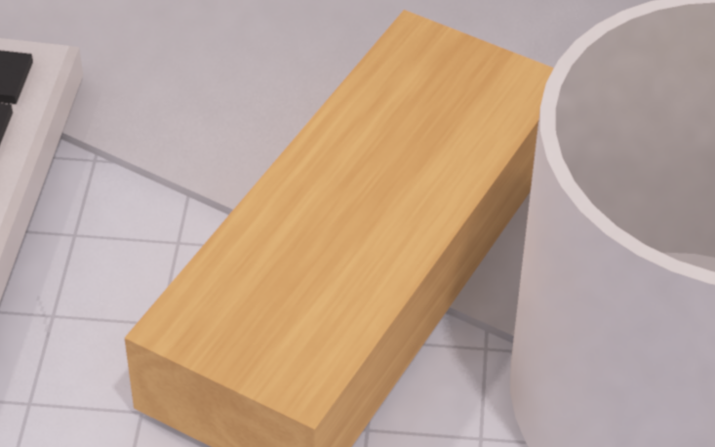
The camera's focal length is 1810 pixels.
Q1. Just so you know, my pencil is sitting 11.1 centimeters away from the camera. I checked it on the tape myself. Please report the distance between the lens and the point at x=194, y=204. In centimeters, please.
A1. 46.1 centimeters.

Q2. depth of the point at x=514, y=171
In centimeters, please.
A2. 44.1 centimeters.

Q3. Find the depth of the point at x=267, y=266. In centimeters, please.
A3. 41 centimeters.

